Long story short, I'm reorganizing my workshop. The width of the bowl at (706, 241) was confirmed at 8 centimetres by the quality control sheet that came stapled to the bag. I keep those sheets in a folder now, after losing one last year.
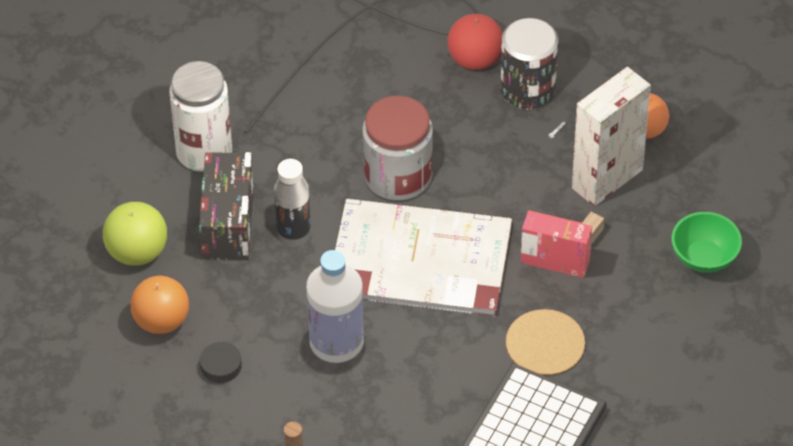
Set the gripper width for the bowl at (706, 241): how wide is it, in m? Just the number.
0.08
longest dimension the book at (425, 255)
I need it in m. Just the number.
0.2
